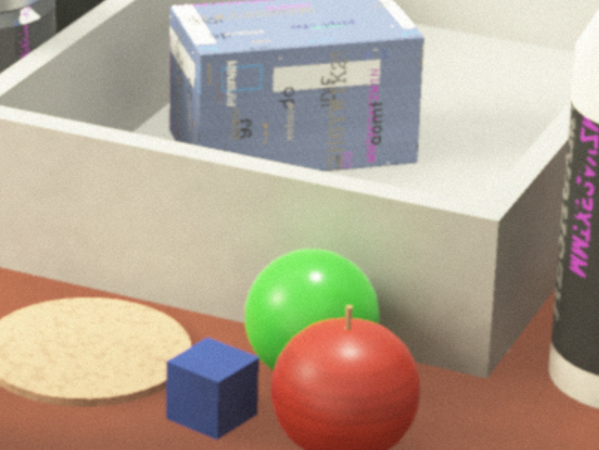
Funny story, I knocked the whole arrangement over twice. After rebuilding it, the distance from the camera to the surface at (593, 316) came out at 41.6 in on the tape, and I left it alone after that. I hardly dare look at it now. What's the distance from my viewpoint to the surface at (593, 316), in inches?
41.6 in
